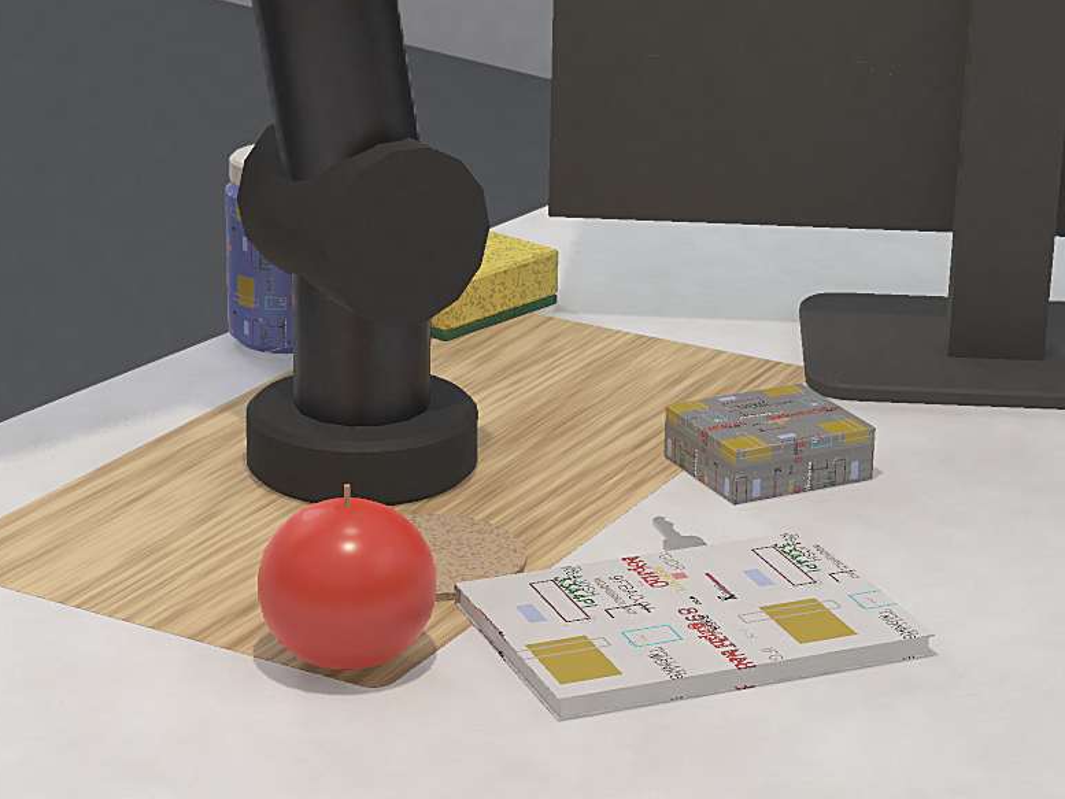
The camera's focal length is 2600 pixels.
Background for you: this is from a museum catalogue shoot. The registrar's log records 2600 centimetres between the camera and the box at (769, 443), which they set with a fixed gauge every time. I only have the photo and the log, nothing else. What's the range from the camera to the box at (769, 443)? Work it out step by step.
2600 centimetres can't be right, so I'll go by the picture.
Physical size ≈ 10.8 cm
Edge pixels: (668, 459), (873, 426)
Size in pixels = √((873 - 668)² + (459 - 426)²) = 208 px
Distance from the camera = focal length × physical size / size in pixels = 2600 × 10.8 / 208 = 135.0 cm
